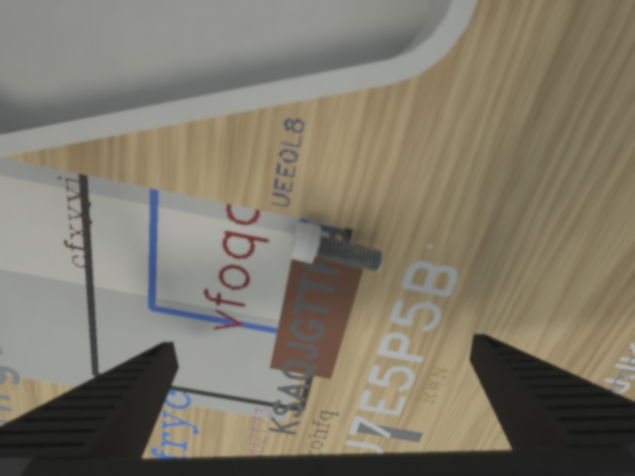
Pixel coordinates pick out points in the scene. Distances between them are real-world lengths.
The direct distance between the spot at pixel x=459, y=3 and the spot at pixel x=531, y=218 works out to 0.075 m.
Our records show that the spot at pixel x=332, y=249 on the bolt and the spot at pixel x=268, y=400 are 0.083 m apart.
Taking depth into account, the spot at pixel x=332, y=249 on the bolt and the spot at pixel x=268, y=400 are 0.083 m apart.
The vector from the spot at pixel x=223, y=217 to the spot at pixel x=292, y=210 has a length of 0.024 m.
